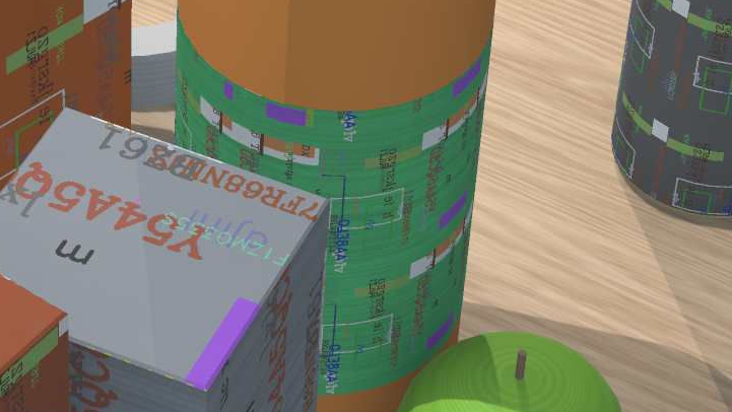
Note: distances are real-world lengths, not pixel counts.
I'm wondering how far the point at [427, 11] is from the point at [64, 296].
14.6 centimeters
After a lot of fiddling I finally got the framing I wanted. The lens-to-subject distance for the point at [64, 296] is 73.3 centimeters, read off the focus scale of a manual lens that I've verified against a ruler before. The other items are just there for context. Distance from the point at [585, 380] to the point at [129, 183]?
19.9 centimeters
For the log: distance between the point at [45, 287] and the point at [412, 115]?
15.3 centimeters
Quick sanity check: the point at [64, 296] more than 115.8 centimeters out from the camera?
No
